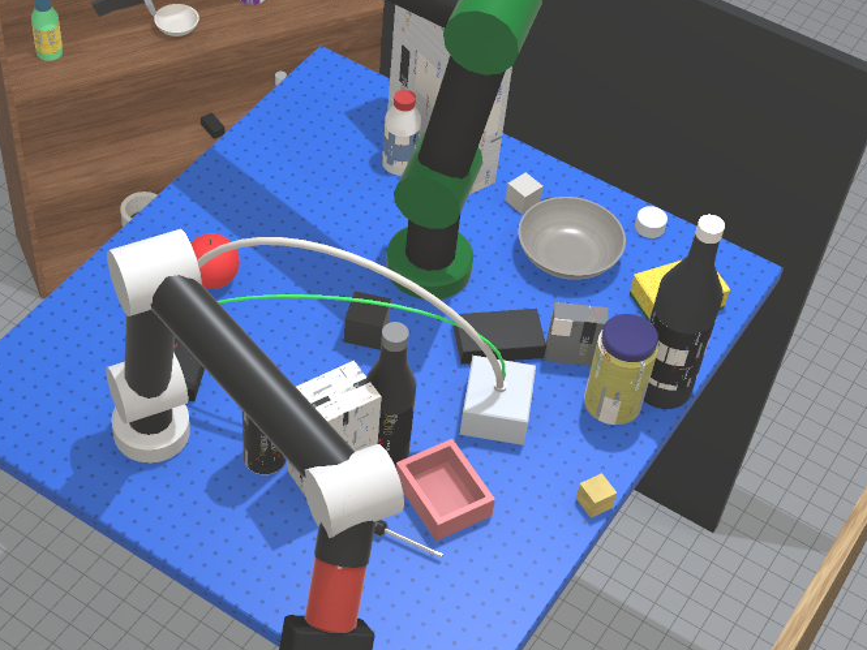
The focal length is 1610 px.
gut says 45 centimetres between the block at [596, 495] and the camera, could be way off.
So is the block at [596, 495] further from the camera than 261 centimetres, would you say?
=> no
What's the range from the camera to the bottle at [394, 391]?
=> 185 centimetres
